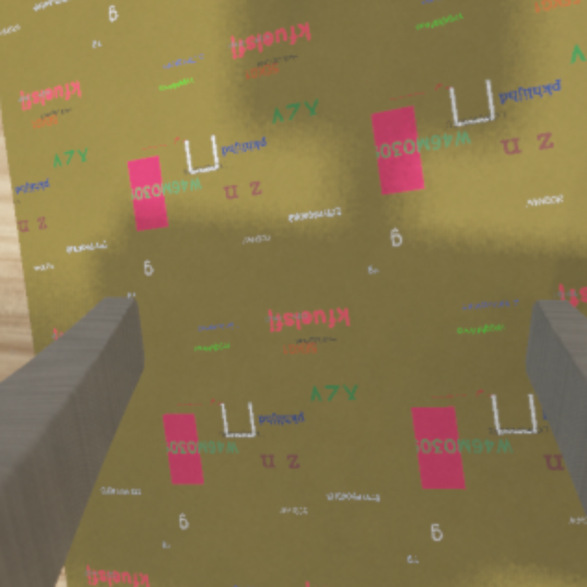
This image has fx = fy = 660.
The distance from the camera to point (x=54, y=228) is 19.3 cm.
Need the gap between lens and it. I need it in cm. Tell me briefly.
Point (x=54, y=228) sits 19.3 cm from the camera.
